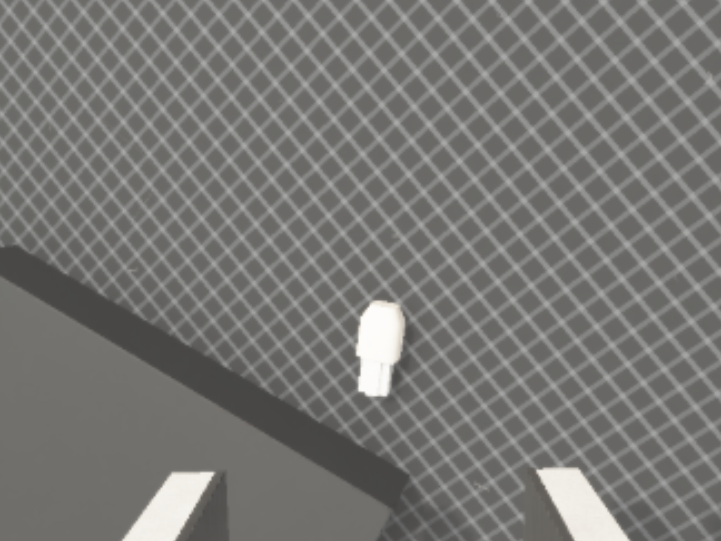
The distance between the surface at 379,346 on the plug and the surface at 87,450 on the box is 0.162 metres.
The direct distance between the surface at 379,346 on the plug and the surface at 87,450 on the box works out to 0.162 metres.
